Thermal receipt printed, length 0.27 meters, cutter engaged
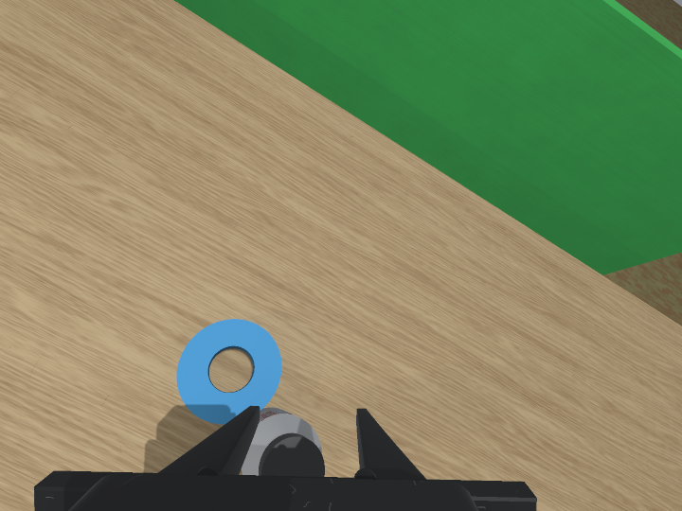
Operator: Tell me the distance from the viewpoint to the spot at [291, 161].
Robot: Roughly 0.34 meters.
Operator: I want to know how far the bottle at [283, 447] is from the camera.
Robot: Roughly 0.157 meters.
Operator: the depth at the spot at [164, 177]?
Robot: Roughly 0.293 meters.
